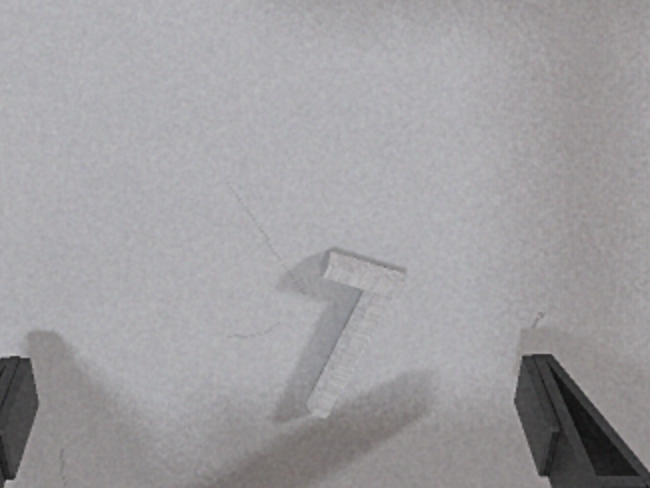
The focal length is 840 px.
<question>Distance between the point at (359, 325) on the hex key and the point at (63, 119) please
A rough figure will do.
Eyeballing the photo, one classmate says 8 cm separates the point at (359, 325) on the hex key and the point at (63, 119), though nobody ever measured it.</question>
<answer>~6 cm</answer>
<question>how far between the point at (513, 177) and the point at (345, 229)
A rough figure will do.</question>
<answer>~3 cm</answer>
